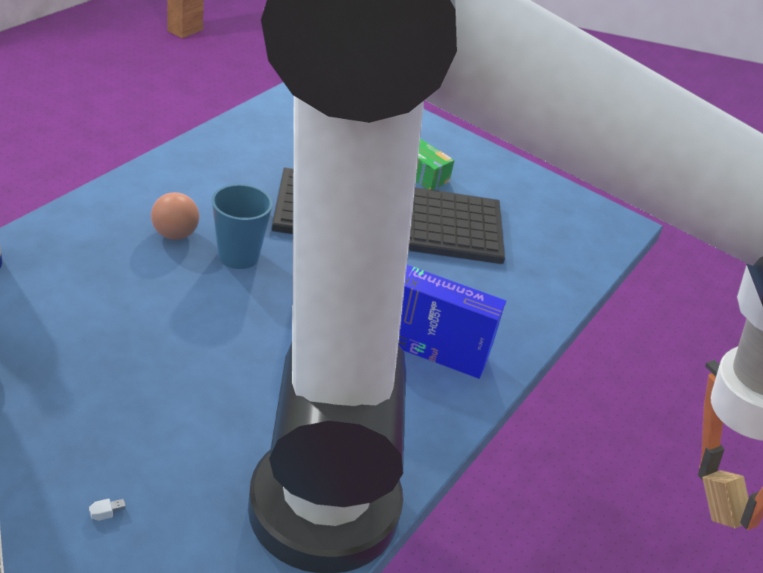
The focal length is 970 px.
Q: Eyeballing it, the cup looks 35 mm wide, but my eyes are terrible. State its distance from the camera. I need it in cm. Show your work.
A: Actual span ≈ 5.9 cm
Endpoints: (215, 226), (266, 226)
Span in pixels = 266 − 215 = 51 px
Distance = focal length × actual span / span in pixels = 970 × 5.9 / 51 = 112.2 cm
